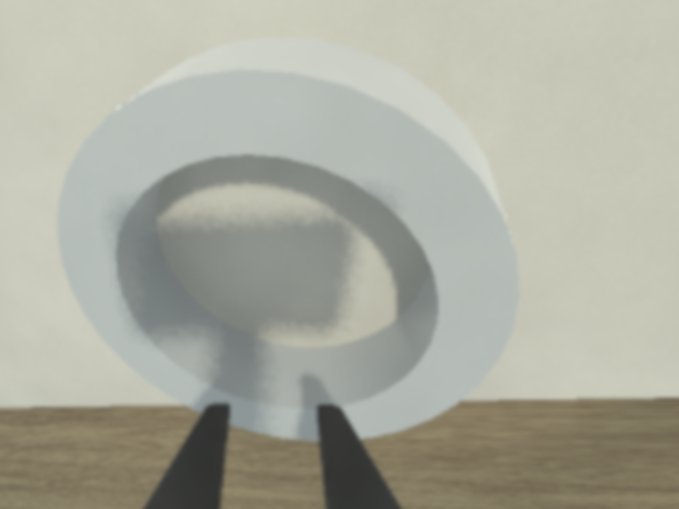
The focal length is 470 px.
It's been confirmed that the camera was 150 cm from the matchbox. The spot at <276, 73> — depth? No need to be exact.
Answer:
8 cm.
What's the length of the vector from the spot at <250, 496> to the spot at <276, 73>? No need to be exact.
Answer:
200 cm.
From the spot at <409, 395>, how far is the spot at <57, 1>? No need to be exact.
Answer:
12 cm.
